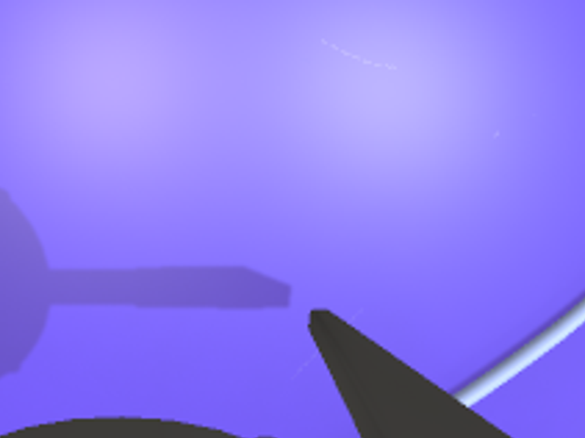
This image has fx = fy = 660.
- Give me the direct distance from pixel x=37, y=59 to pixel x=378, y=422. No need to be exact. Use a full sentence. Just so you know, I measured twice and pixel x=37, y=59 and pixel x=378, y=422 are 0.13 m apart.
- The distance from pixel x=37, y=59 to pixel x=378, y=422 is 0.13 m.
